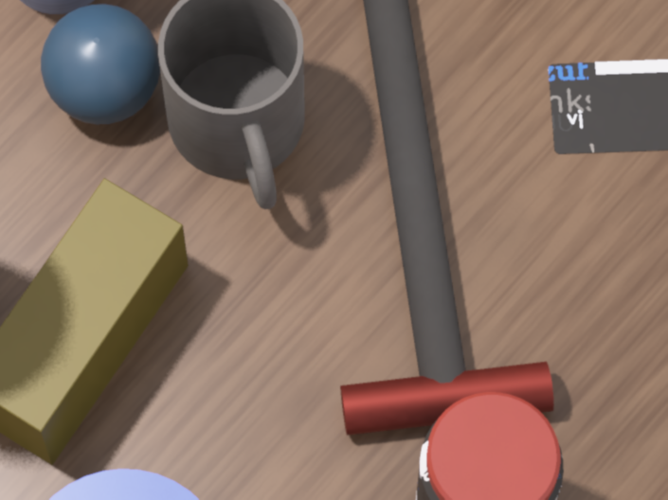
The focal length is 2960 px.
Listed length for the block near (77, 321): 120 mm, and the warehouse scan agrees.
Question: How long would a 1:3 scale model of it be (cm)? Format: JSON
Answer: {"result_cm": 4}

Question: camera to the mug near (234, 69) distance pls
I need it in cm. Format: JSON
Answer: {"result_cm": 138}

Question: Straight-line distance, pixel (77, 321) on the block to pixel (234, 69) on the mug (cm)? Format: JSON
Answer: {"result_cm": 16}

